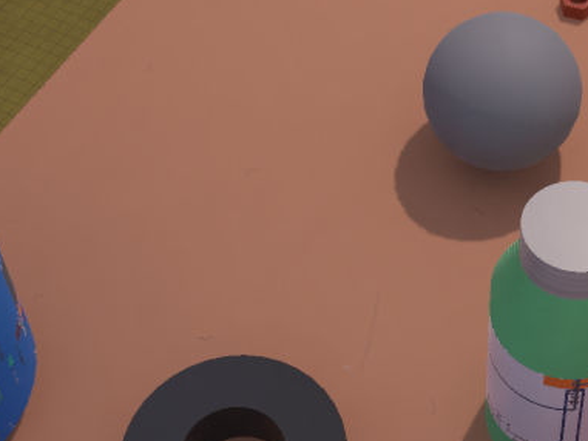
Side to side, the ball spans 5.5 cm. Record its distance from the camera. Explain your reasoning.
Real size ≈ 5.5 cm (your figure)
Endpoints: (423, 91), (581, 91)
Size in pixels = 581 − 423 = 158 px
Focal length ≈ 1450 px
Depth = focal length × real size ÷ size in pixels = 1450 × 5.5 ÷ 158 = 50.5 cm
